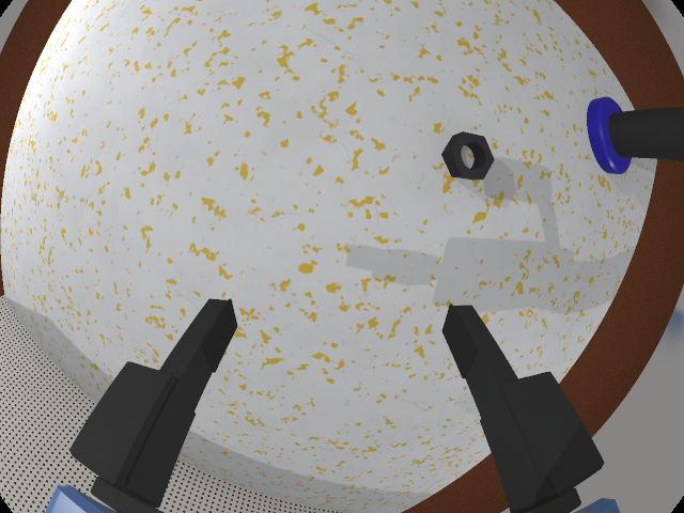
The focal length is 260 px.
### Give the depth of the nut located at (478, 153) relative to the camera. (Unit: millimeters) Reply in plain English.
The camera is separated from the nut located at (478, 153) by 164 mm.

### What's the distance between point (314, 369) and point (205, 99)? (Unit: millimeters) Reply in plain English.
The 3D distance between point (314, 369) and point (205, 99) comes to 239 mm.

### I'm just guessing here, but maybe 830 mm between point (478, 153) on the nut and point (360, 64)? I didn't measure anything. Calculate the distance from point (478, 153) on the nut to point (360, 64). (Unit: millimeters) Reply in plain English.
Measured in 3D, the distance from point (478, 153) on the nut to point (360, 64) is 108 mm.

